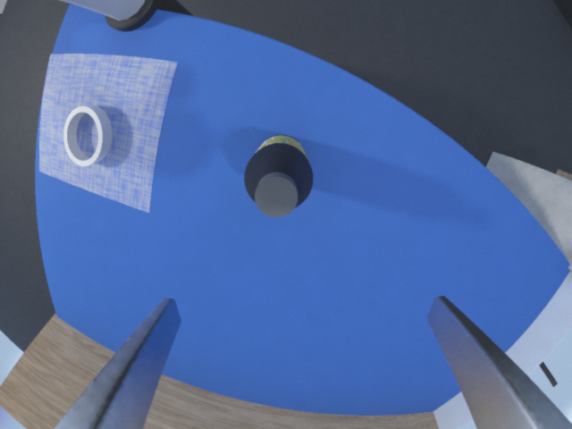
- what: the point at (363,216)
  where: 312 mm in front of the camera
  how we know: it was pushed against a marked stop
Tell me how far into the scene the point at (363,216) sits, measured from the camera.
312 mm

